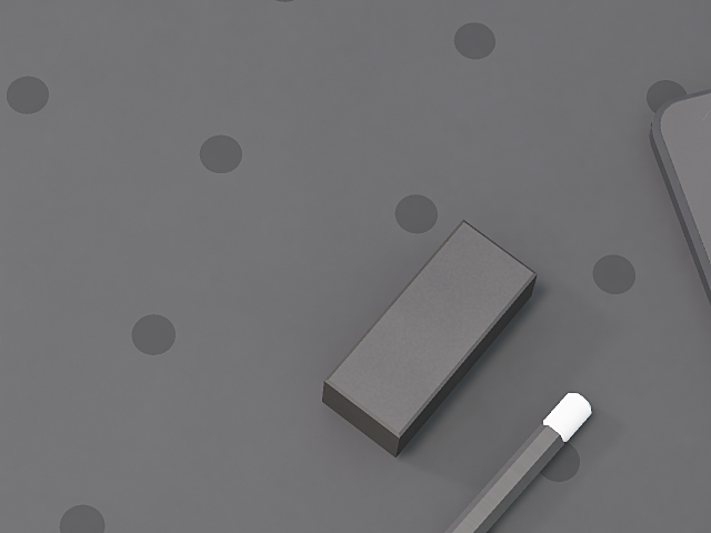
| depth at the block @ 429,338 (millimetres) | 699 |
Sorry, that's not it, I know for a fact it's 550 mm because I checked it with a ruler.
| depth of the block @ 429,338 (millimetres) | 550 |
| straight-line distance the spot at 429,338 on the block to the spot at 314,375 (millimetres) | 26 |
